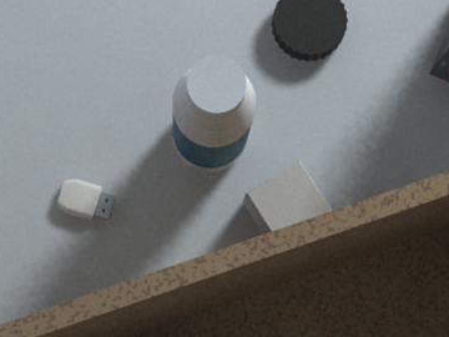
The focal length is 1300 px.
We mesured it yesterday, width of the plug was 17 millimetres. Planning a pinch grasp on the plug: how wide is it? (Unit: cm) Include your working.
True span ≈ 1.7 cm (as stated)
No estimate is needed, so the answer is 1.7 cm.
